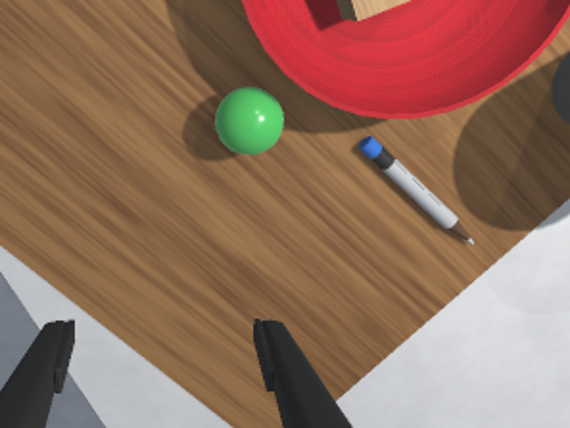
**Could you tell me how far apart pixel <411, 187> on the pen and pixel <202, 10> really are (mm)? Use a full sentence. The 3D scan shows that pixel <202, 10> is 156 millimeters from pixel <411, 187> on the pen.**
The Euclidean distance from pixel <411, 187> on the pen to pixel <202, 10> measures 156 millimeters.

